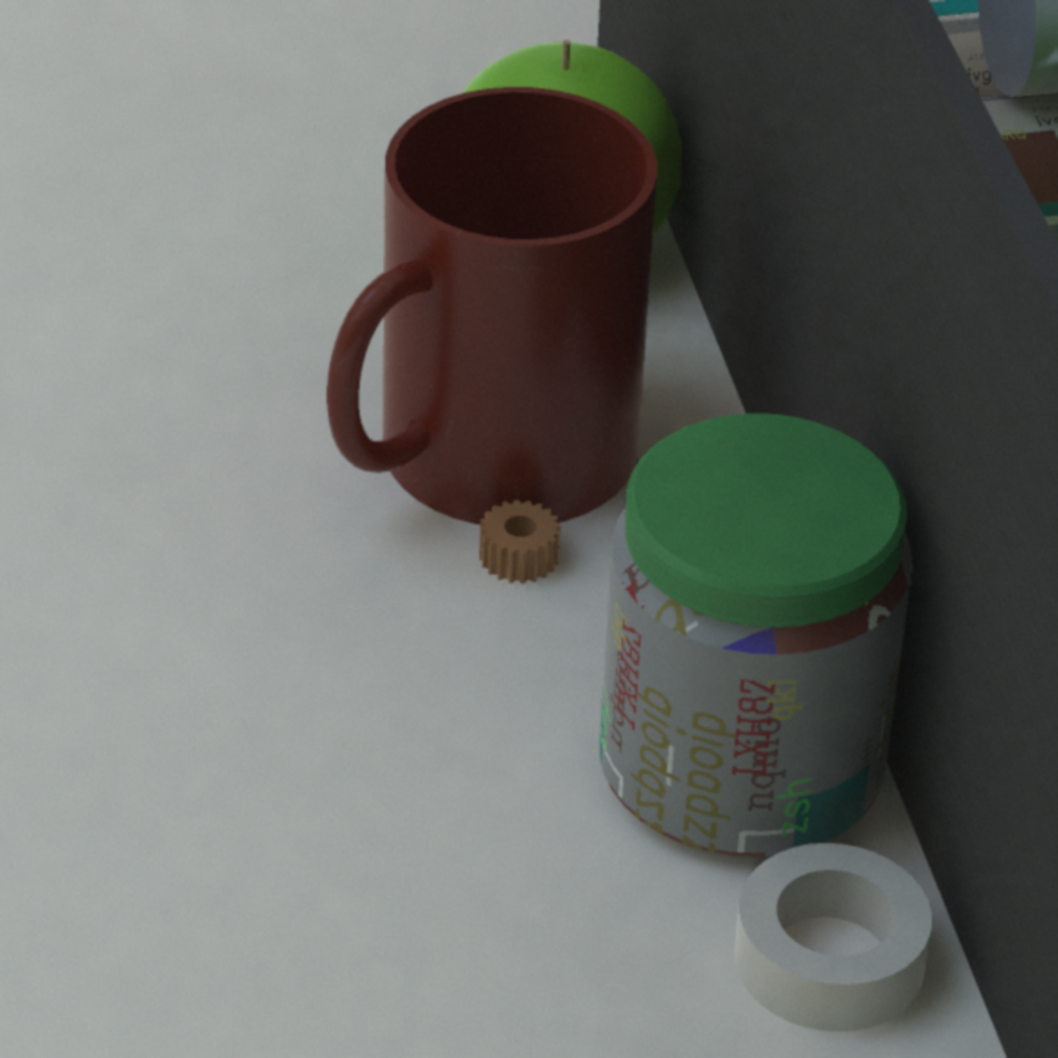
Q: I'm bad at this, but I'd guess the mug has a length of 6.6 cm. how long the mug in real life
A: 13.6 cm.
